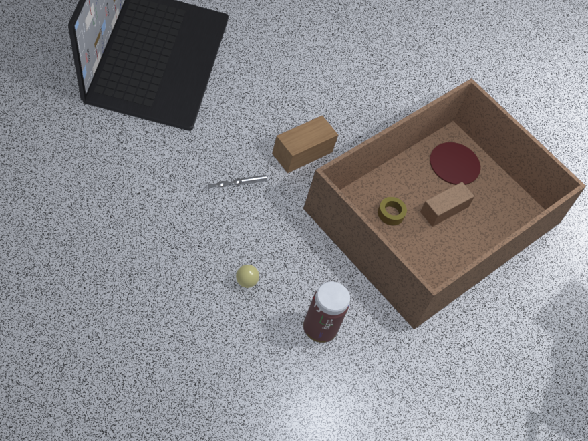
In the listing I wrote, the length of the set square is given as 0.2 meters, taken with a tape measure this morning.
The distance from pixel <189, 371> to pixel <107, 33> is 0.7 meters.
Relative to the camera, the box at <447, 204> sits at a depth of 1.9 meters.
